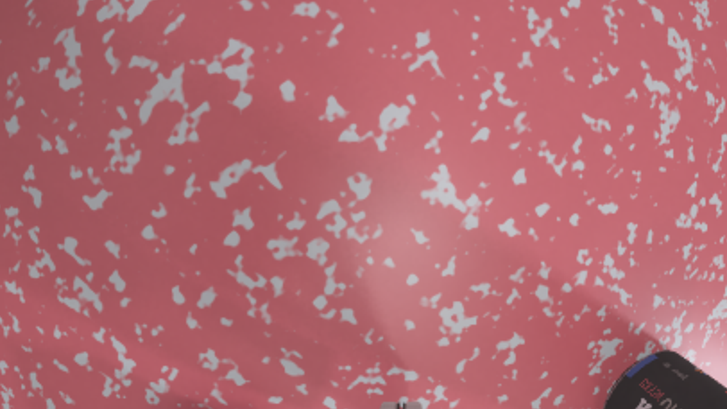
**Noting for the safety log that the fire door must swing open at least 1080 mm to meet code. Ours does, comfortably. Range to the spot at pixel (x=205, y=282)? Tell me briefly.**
Roughly 129 mm.

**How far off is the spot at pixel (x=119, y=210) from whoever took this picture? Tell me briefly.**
That's 121 mm.

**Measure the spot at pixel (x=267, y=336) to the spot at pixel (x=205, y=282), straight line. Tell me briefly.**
Somewhere around 26 mm.

